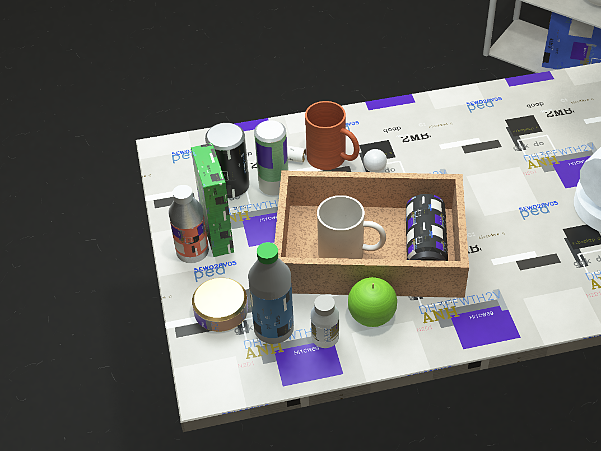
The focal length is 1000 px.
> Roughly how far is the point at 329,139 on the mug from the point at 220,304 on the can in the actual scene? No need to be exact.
Somewhere around 37 cm.
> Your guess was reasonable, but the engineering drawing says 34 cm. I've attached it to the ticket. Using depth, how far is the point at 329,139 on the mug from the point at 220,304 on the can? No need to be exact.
It comes to 34 cm.
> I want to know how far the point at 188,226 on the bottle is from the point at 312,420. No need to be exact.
I get 68 cm.
